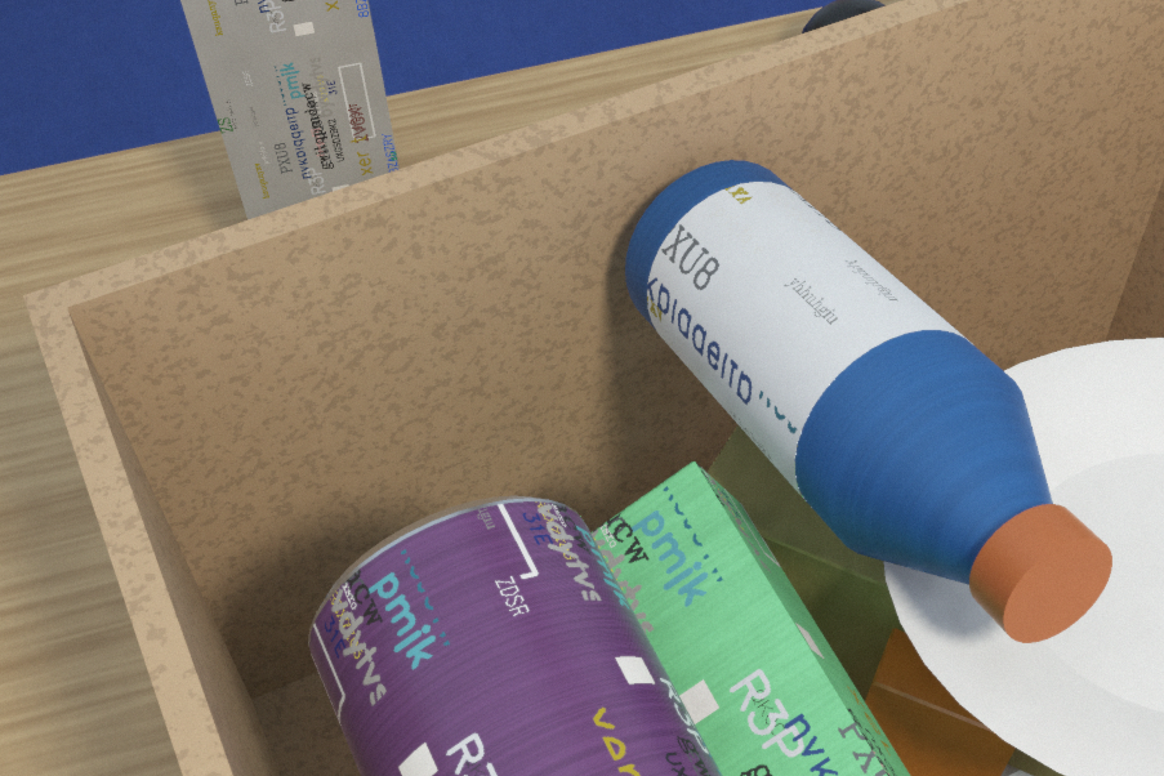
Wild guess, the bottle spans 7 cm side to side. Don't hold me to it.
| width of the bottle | 5.6 cm |
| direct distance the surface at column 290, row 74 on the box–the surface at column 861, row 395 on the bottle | 30.7 cm |
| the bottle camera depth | 36.5 cm |
